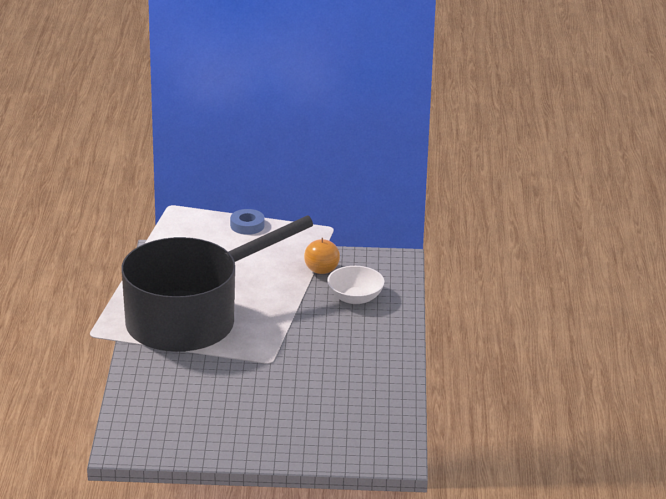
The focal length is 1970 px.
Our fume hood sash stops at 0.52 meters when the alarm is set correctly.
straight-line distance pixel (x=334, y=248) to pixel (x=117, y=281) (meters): 1.69
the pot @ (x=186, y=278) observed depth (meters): 3.58
